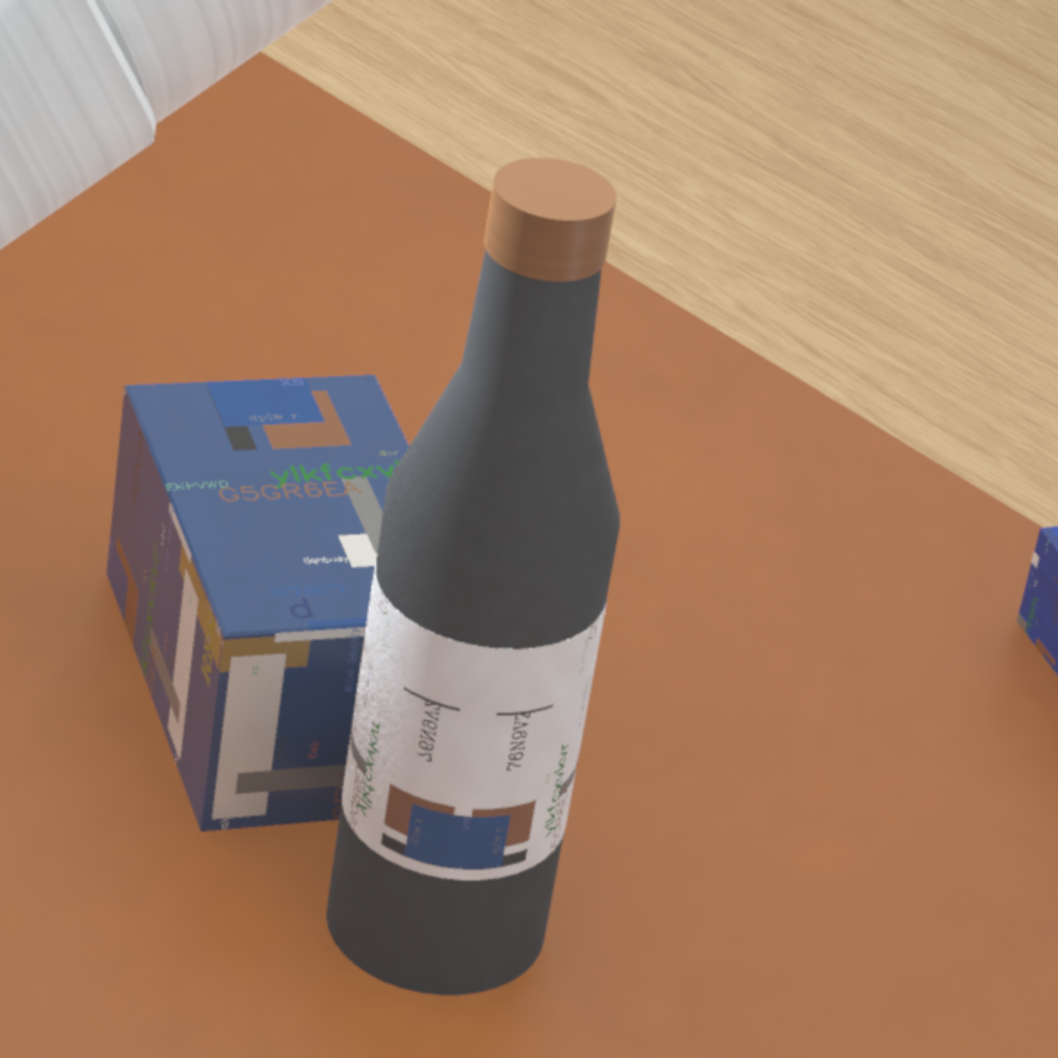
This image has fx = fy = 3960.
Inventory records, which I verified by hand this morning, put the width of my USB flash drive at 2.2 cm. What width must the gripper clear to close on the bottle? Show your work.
Depth ≈ 100.1 cm
Endpoints: (377, 559), (607, 593)
Apparent size = √((607 − 377)² + (593 − 559)²) = 232 px
Real size = depth × apparent size ÷ focal length = 100.1 × 232 ÷ 3960 = 5.9 cm
